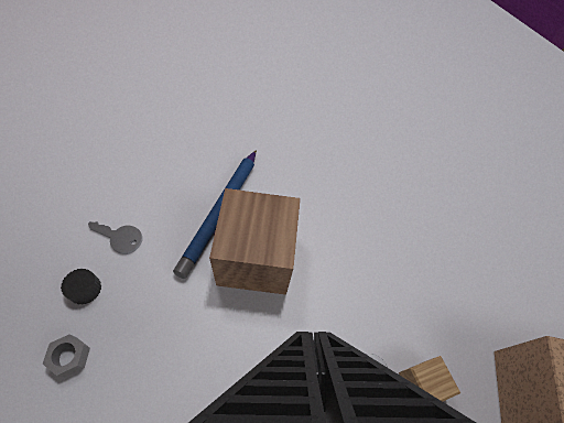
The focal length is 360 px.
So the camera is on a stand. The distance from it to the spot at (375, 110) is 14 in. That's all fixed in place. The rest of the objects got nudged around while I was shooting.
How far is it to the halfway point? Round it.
7 in
